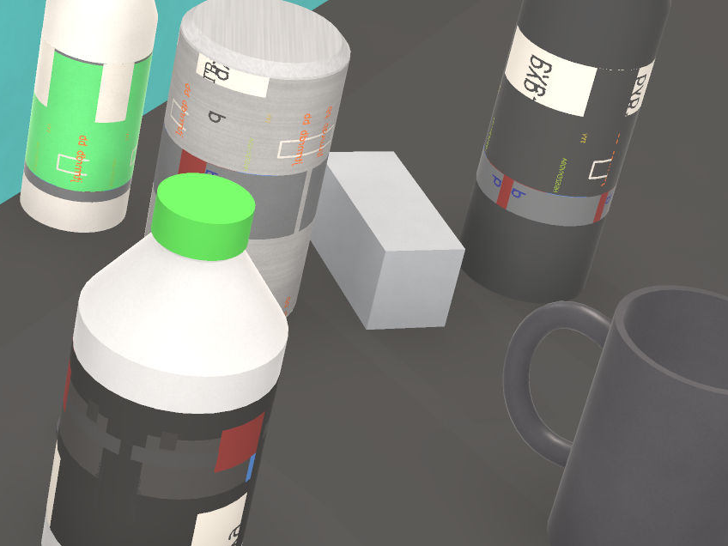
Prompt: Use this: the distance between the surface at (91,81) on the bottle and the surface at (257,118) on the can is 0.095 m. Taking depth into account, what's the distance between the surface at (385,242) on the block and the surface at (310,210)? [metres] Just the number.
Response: 0.04

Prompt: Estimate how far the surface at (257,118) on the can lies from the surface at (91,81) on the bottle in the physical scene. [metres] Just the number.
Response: 0.095

